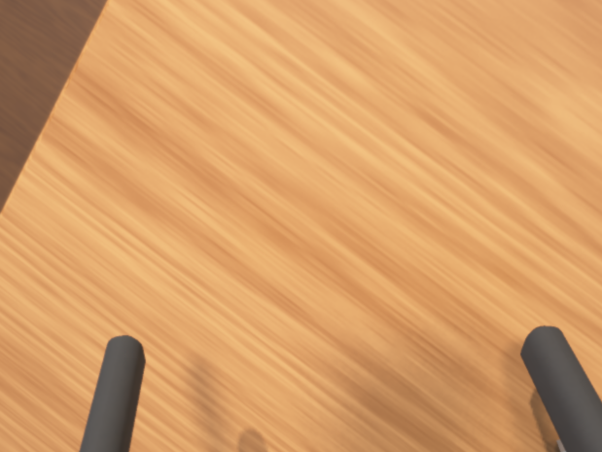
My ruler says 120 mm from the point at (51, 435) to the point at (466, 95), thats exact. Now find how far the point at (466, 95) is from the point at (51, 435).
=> 120 mm.
